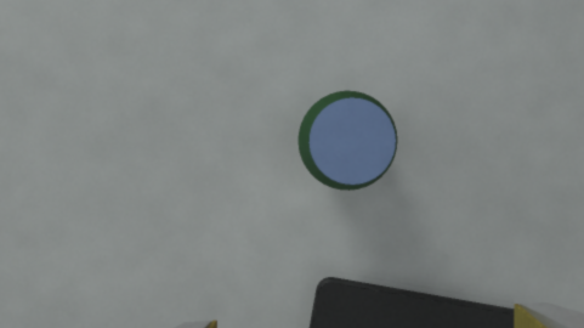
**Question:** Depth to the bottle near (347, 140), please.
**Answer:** 15 centimeters

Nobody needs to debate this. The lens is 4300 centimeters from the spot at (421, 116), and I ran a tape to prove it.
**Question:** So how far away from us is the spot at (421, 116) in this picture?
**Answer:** 4300 centimeters can't be right. It looks like about 28 centimeters.

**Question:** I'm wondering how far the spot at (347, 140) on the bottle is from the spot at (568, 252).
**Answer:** 22 centimeters

